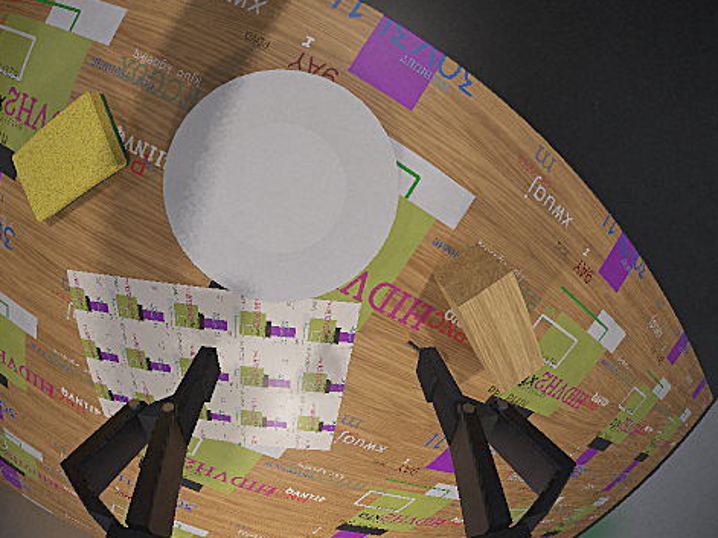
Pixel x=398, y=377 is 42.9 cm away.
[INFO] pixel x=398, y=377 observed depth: 42.9 cm.
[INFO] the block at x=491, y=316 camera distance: 31.5 cm.
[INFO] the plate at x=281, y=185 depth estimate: 31.5 cm.
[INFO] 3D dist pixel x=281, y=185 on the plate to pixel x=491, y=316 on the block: 23.6 cm.
